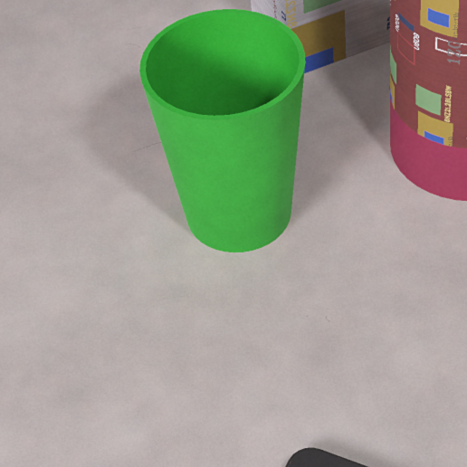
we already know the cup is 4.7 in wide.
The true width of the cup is 4.7 in.
